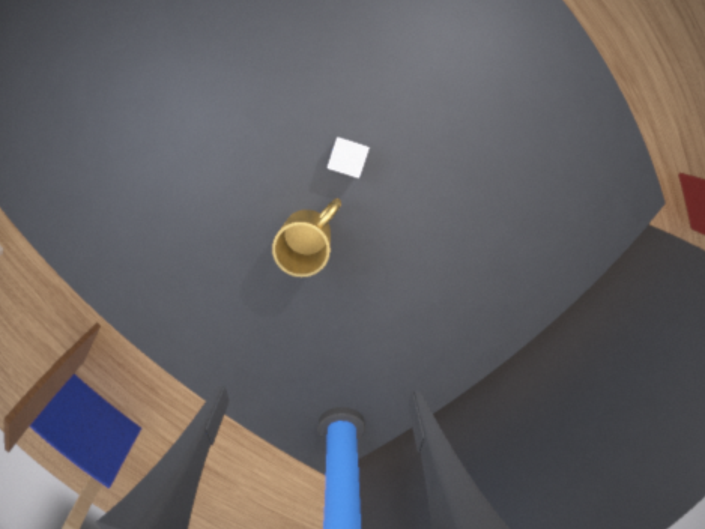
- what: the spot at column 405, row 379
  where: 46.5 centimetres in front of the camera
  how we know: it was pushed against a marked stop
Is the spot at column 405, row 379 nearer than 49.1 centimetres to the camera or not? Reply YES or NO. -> YES
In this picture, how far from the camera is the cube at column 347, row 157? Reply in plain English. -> Depth: 32.5 centimetres.
